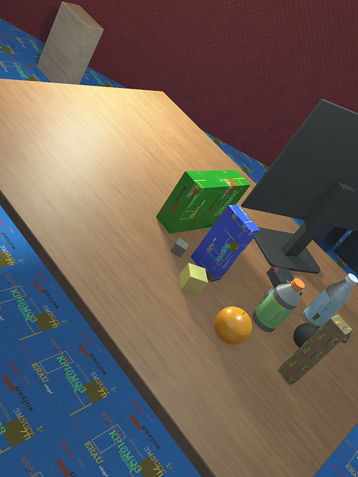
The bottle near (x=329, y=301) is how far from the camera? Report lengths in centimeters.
The bottle near (x=329, y=301) sits about 134.8 centimetres away.
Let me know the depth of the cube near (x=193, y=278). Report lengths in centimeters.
Somewhere near 121.9 centimetres.
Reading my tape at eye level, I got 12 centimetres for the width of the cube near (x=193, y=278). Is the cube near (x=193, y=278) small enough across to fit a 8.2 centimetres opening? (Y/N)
N.
